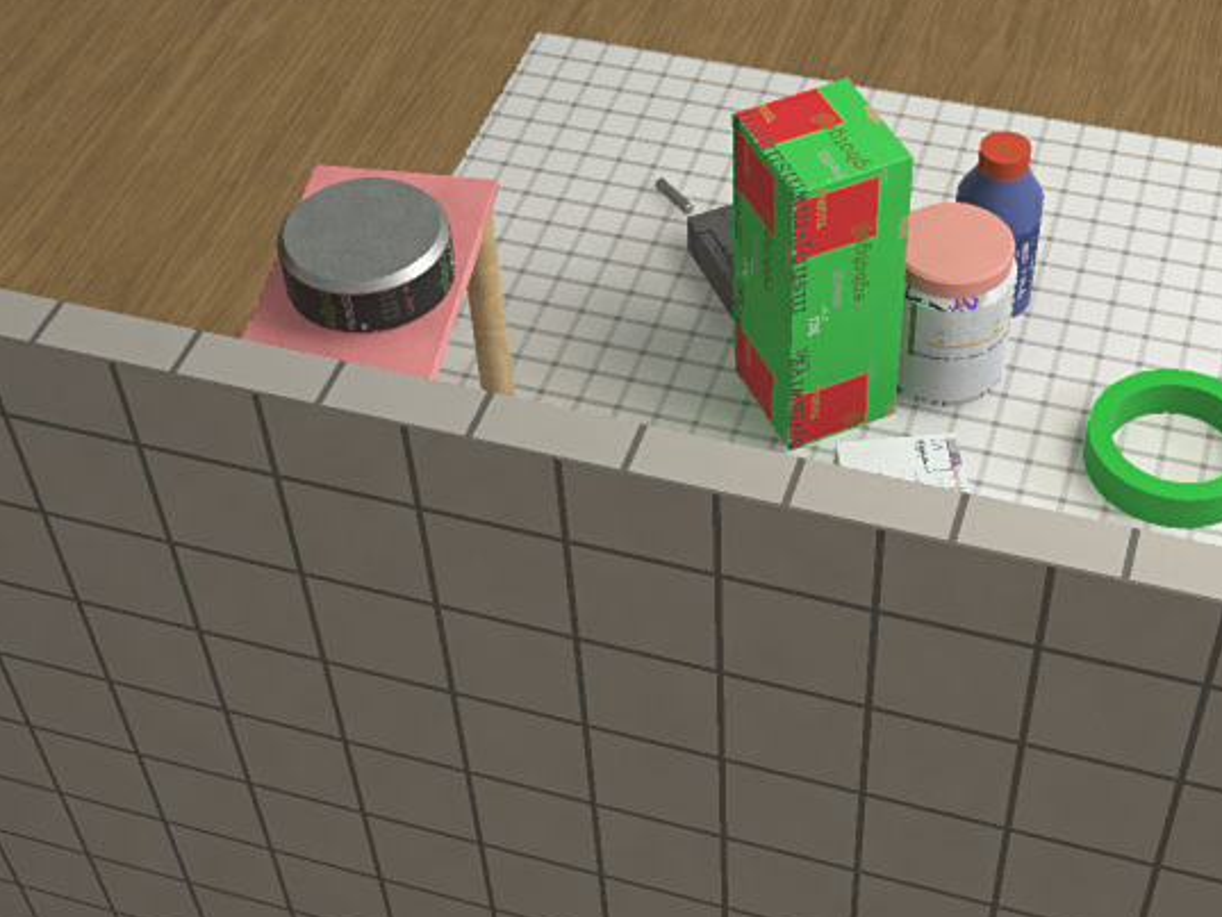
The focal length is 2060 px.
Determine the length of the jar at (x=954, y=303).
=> around 0.114 m
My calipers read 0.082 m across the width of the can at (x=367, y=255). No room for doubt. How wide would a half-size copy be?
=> 0.041 m
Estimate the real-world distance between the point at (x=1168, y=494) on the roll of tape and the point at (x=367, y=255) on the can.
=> around 0.454 m
